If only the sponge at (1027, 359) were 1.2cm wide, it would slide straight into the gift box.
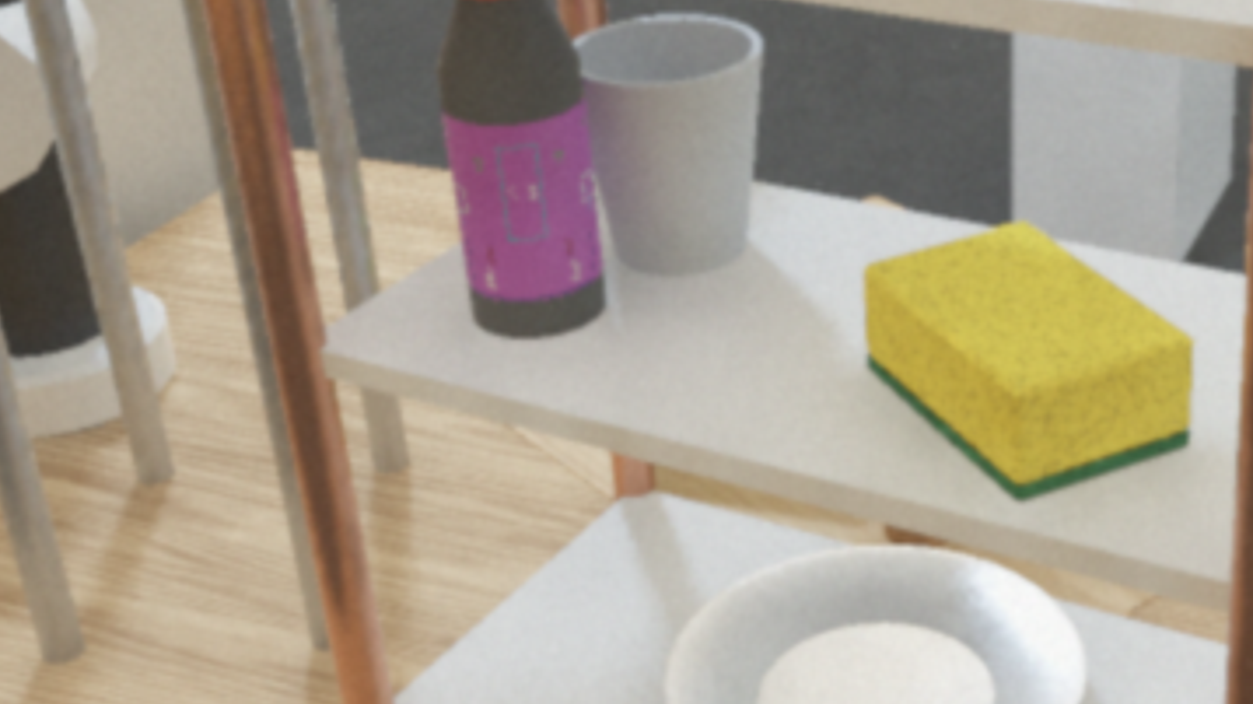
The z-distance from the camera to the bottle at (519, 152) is 68.3cm.
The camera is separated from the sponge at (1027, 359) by 61.3cm.
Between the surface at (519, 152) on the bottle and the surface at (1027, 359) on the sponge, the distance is 18.9cm.
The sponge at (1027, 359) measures 7.1cm across.
